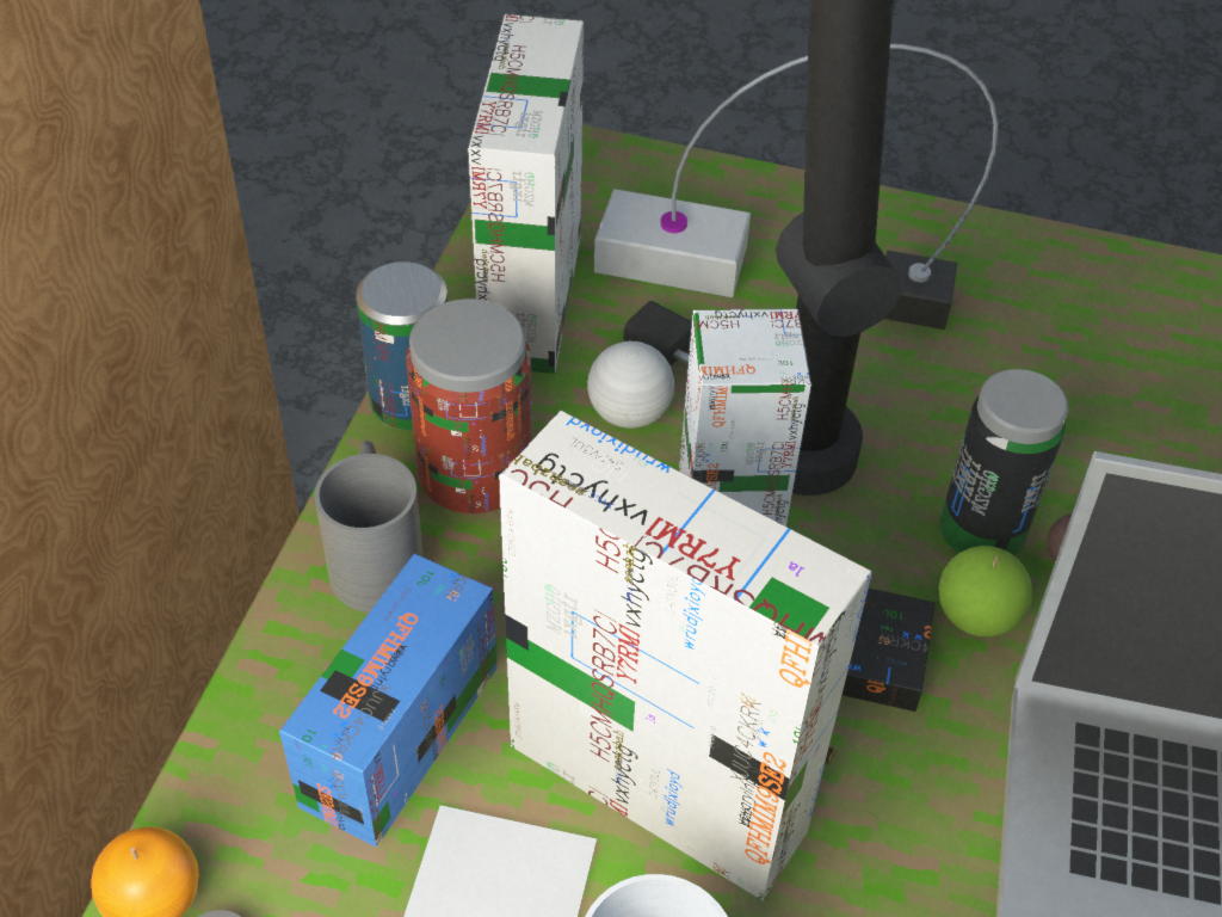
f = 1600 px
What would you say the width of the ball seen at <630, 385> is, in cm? 6.5 centimetres
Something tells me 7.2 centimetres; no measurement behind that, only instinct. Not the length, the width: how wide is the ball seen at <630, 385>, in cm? 6.5 centimetres
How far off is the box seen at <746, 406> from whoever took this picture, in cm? 98.3 centimetres
